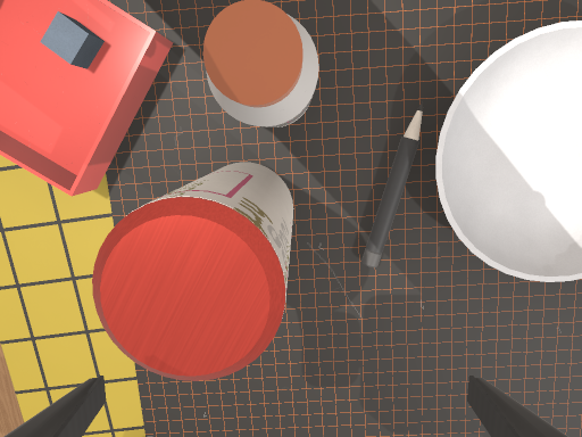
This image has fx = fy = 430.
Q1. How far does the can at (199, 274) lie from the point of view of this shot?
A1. 11.2 cm

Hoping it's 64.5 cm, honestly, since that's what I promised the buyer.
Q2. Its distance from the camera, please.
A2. 11.2 cm

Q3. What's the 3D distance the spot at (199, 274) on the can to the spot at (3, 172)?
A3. 19.6 cm

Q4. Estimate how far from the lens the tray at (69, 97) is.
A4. 23.2 cm

